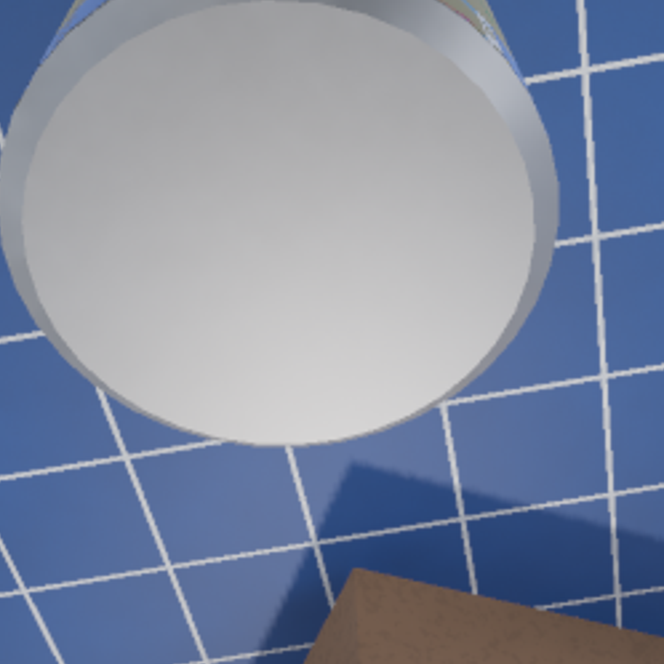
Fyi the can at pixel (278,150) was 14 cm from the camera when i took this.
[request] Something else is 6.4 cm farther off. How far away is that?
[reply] Going by the figure you gave, it's 20.4 cm.
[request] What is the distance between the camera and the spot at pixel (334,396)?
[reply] It's 16.4 cm away.
